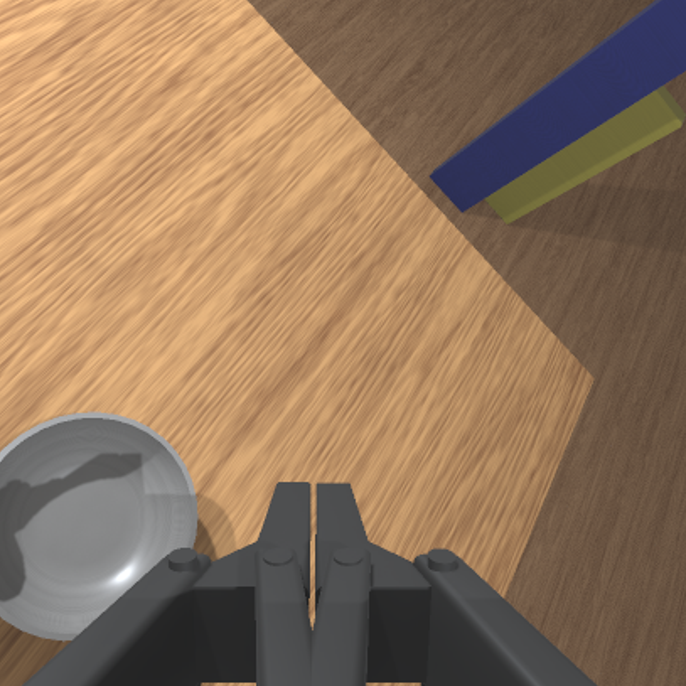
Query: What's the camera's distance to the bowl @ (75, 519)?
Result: 32.9 cm
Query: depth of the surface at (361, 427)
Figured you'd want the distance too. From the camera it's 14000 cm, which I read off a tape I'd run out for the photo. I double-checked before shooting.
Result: About 44.3 cm, going by the photo. Is 14000 cm a typo?
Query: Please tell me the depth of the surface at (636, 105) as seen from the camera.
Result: 141.4 cm
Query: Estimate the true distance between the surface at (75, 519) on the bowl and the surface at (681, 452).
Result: 208.4 cm
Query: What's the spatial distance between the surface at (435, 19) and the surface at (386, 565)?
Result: 209.7 cm
